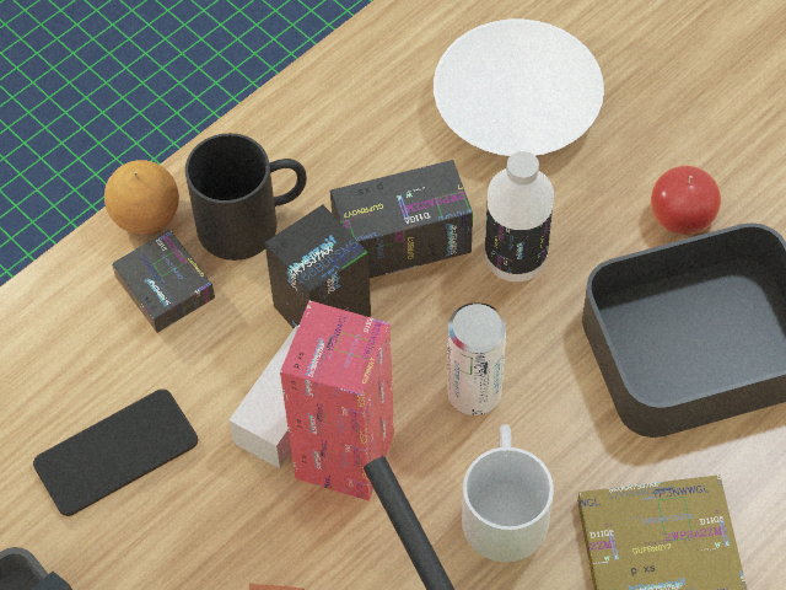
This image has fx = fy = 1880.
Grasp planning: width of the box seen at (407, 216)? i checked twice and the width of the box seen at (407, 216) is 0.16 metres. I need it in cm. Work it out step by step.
Real size ≈ 16.0 cm (given)
So the width is 16.0 cm.
